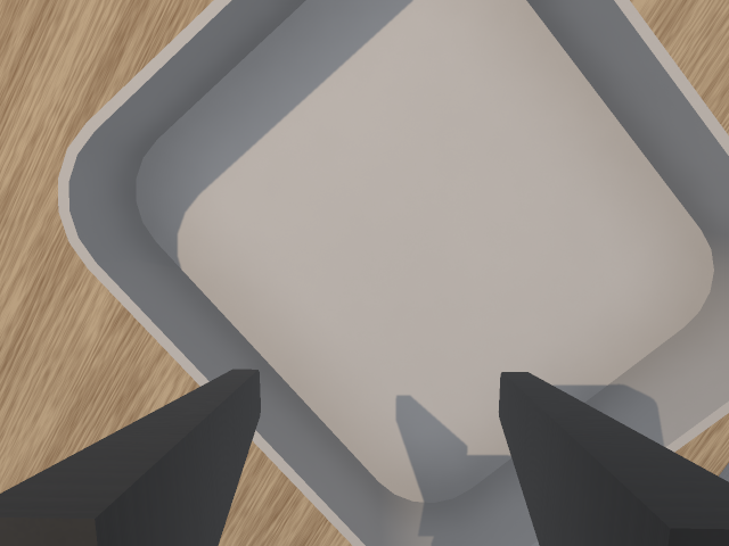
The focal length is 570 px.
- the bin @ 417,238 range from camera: 27.8 centimeters
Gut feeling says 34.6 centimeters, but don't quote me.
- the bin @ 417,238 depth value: 27.8 centimeters
